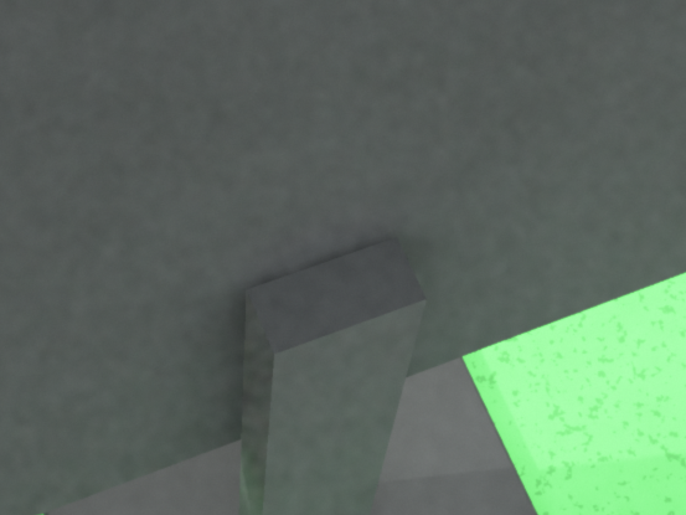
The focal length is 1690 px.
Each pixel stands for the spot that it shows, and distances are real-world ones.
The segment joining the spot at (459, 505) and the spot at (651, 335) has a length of 0.143 m.
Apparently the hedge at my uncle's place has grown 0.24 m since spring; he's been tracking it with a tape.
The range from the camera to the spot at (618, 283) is 0.721 m.
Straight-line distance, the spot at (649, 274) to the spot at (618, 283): 0.017 m.
